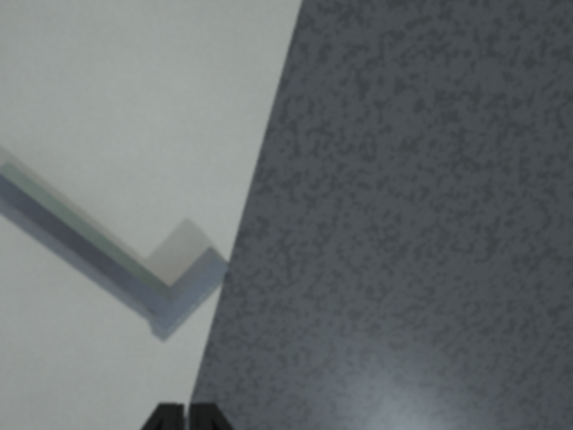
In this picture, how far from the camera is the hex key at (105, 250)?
13.4 cm.
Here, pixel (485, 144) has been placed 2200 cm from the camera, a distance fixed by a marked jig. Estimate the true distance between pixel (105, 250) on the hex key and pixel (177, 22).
5.9 cm.
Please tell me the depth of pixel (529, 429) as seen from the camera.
21.9 cm.
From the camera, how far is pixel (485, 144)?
2200 cm can't be right. It looks like about 17 cm.
